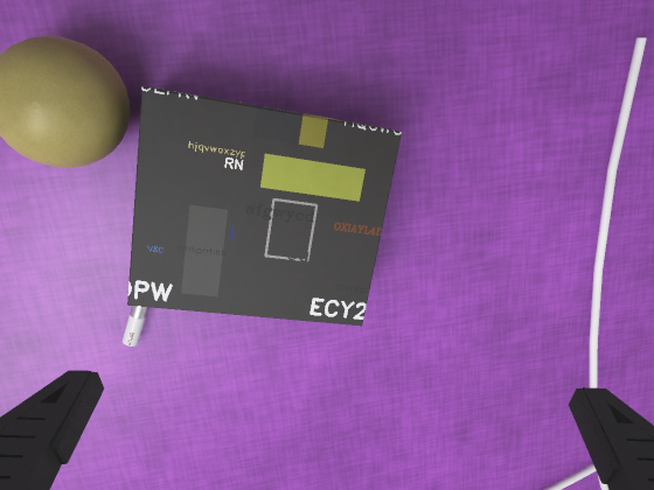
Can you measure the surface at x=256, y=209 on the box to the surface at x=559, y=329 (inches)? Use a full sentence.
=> The vector from the surface at x=256, y=209 on the box to the surface at x=559, y=329 has a length of 10.6 inches.
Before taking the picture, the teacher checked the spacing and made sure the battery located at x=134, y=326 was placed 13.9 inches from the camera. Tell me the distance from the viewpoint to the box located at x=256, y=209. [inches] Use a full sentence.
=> Measured from the camera, the box located at x=256, y=209 is 11.6 inches away.
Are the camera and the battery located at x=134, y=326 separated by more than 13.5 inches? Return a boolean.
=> true
